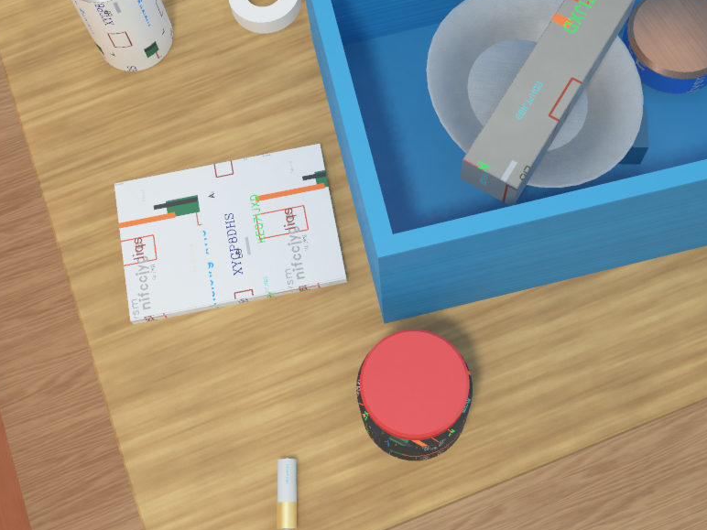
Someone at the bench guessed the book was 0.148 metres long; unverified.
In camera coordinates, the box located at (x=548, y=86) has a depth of 0.782 metres.
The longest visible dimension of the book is 0.171 metres.
